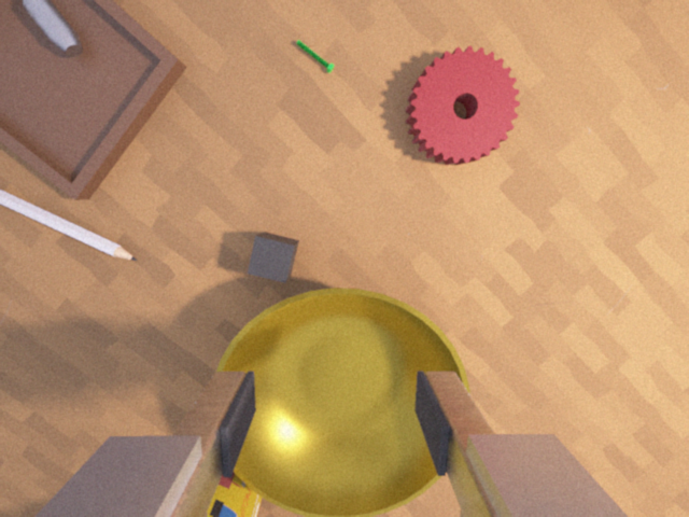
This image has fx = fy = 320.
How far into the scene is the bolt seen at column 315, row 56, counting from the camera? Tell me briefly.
Estimated at 180 mm.
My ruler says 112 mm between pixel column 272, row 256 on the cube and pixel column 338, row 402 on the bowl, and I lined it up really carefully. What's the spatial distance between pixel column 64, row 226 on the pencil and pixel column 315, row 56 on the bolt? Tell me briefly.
Straight line: 177 mm.
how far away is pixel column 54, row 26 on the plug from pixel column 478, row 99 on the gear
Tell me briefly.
221 mm
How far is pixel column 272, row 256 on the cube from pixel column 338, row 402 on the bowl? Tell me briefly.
Straight line: 112 mm.
